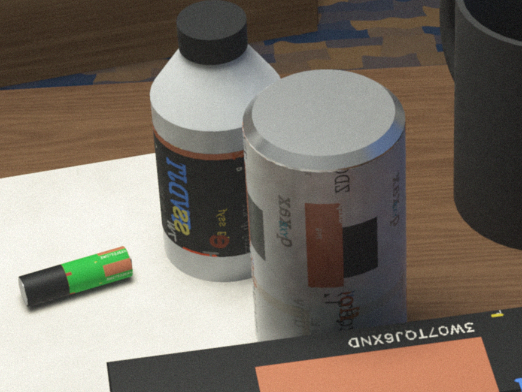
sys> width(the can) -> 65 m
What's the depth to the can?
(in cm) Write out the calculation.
65 m can't be right, so I'll go by the picture.
Physical size ≈ 6.5 cm
Edges: (247, 208), (405, 198)
Size in the image = √((405 − 247)² + (208 − 198)²) = 158 px
Focal length ≈ 2300 px
Distance from the camera = focal length × physical size ÷ size in the image = 2300 × 6.5 ÷ 158 = 94.6 cm
